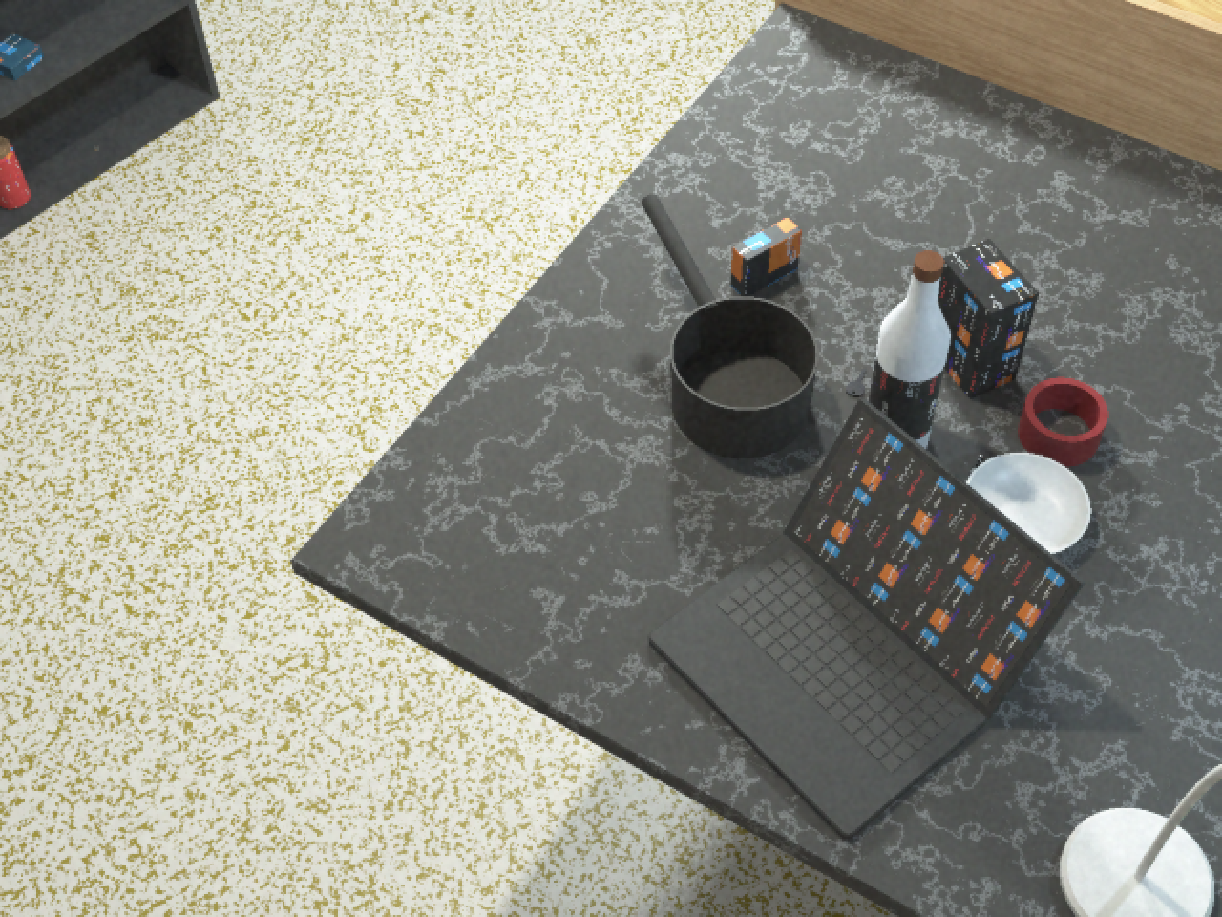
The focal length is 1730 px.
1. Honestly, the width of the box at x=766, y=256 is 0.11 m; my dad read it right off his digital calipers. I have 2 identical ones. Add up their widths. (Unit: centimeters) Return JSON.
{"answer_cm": 22}
